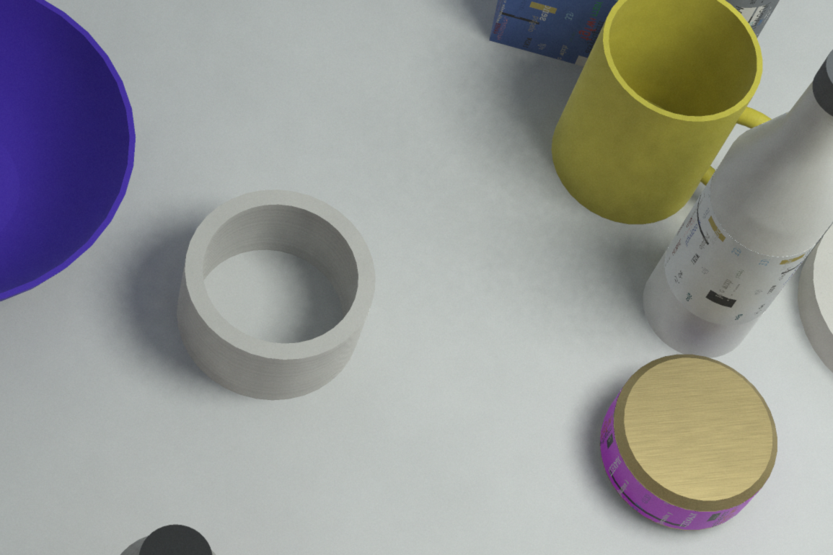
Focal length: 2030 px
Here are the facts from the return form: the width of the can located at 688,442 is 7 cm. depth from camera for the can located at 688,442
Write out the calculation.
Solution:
True size = 7.0 cm (your figure)
Edge pixels: (619, 393), (757, 492)
Size in pixels = √((757 − 619)² + (492 − 393)²) = 170 px
Distance from the camera = focal length × true size ÷ size in pixels = 2030 × 7.0 ÷ 170 = 83.6 cm
